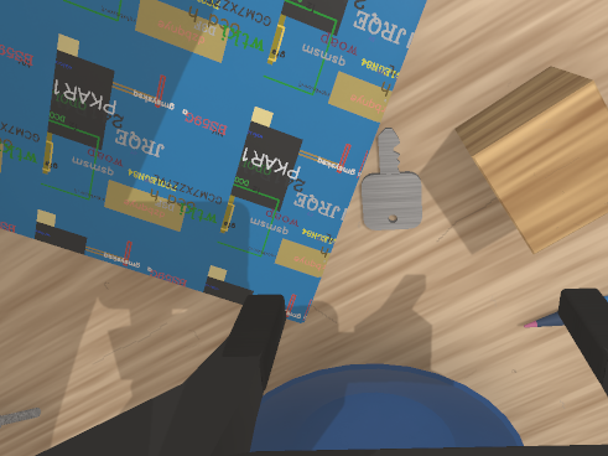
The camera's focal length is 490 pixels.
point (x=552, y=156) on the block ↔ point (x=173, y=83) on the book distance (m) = 0.133
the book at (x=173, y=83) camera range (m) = 0.18
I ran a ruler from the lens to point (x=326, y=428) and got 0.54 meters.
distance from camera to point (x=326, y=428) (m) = 0.54
